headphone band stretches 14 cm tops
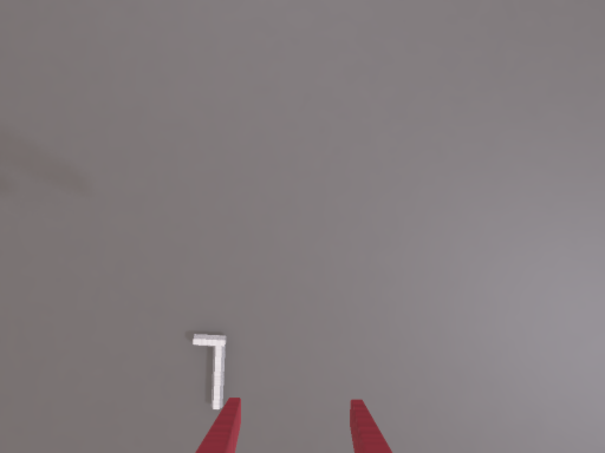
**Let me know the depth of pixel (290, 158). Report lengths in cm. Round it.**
About 23 cm

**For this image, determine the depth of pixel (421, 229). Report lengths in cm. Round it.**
About 24 cm

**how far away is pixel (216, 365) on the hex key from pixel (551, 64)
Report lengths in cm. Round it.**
About 22 cm

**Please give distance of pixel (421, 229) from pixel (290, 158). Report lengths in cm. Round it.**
About 8 cm

